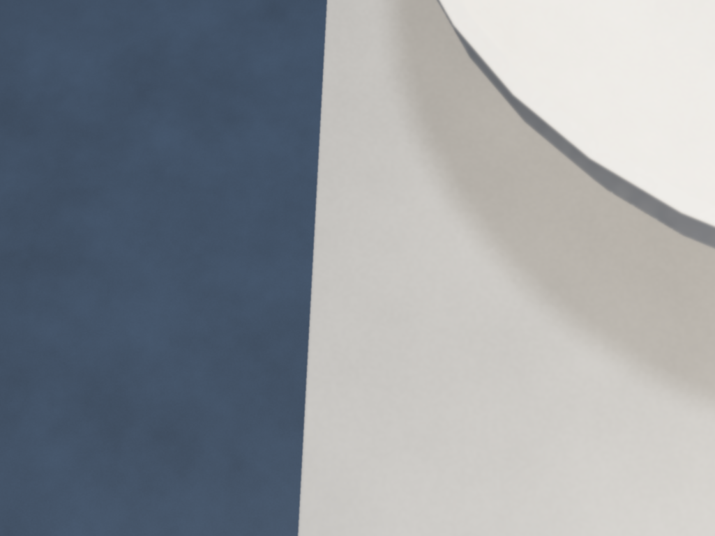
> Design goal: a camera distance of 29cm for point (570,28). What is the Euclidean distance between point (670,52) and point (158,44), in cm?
roughly 74cm
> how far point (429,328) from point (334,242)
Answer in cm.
roughly 2.3cm
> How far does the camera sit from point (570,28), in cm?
roughly 26.7cm
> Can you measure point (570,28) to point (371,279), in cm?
roughly 5.9cm
